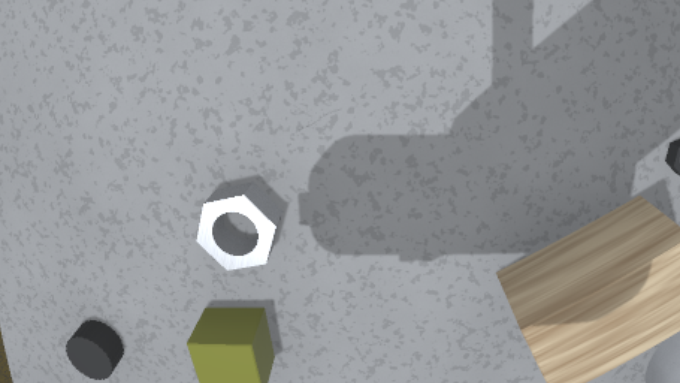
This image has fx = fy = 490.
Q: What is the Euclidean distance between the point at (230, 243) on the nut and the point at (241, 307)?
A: About 1.6 inches.
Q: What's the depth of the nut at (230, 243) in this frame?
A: The nut at (230, 243) sits about 8.5 inches away.
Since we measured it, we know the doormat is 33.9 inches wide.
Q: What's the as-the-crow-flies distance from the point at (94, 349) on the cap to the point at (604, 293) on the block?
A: I'd say 9.8 inches.
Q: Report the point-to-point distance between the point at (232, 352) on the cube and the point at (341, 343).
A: Around 2.3 inches.
